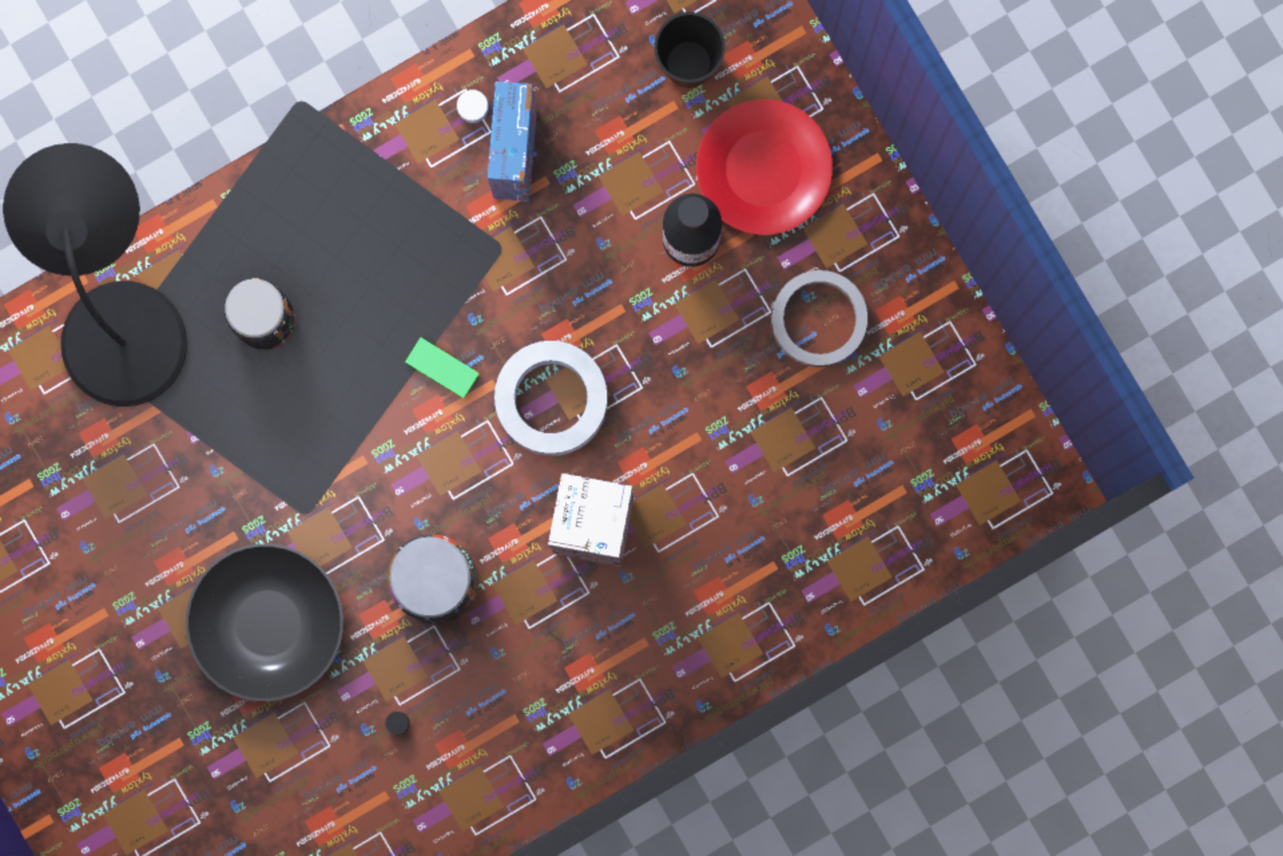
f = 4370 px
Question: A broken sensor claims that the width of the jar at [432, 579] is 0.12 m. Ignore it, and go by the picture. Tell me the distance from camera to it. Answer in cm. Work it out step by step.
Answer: Physical size ≈ 9.3 cm
Endpoints: (400, 547), (464, 611)
Apparent size = sqrt((464 - 400)^2 + (611 - 547)^2) = 91 px
Distance = focal length * physical size / apparent size = 4370 * 9.3 / 91 = 446.6 cm
